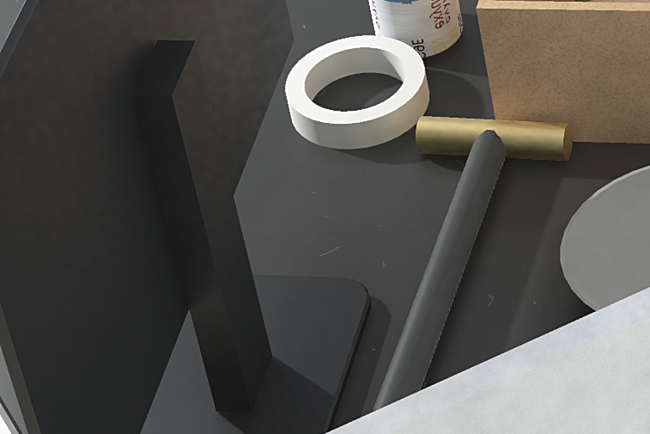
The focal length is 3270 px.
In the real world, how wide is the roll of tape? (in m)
0.1 m
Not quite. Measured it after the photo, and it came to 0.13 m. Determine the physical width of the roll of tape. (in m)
0.13 m
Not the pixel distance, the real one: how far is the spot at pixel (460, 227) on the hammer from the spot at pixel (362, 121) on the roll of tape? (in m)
0.19 m
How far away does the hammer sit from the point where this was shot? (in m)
2.87 m
